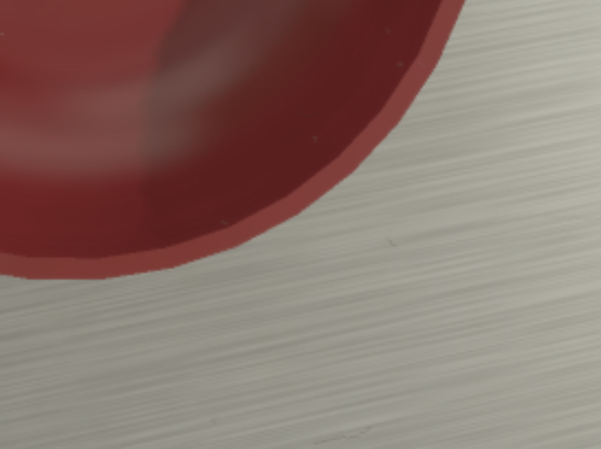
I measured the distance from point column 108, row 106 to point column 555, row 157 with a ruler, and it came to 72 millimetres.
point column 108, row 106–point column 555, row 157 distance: 72 millimetres
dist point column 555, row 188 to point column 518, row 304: 21 millimetres
